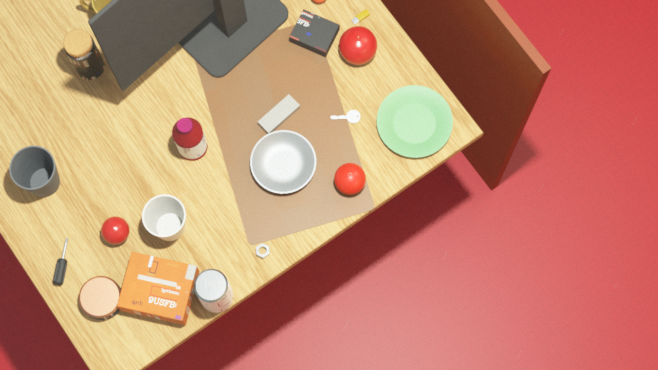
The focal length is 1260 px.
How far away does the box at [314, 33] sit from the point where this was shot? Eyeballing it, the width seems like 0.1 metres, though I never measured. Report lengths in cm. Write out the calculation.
Actual size ≈ 8.8 cm
Edges: (295, 24), (333, 41)
Size in the image = √((333 − 295)² + (41 − 24)²) = 42 px
Distance = focal length × actual size ÷ size in the image = 1260 × 8.8 ÷ 42 = 264.0 cm
